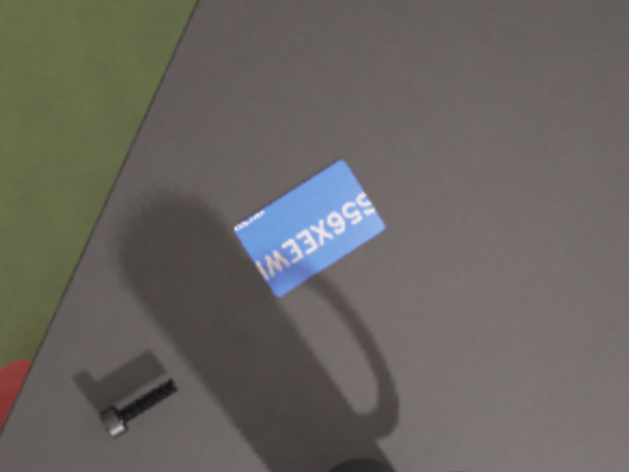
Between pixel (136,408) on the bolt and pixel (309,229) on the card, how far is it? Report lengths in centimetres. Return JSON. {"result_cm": 16}
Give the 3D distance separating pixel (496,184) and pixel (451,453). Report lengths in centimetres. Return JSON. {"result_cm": 18.3}
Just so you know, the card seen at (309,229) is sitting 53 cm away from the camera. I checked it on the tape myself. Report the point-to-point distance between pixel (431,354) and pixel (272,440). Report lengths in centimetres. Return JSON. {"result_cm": 12}
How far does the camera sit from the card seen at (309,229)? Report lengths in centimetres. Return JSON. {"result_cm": 53}
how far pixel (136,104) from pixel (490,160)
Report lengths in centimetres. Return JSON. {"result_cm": 80.3}
